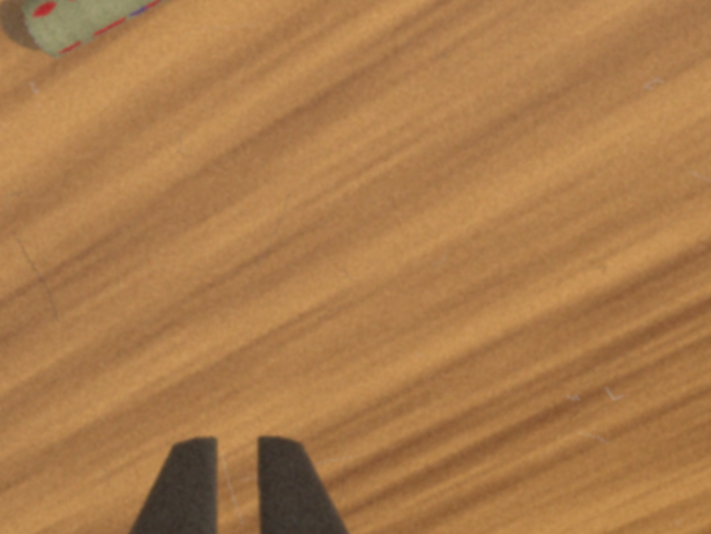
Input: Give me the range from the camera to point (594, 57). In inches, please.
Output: Approximately 8 in
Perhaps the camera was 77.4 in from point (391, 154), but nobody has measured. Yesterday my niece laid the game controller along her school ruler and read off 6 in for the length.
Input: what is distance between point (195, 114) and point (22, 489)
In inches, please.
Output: Approximately 3.9 in
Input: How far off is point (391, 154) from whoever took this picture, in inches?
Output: Approximately 8.3 in
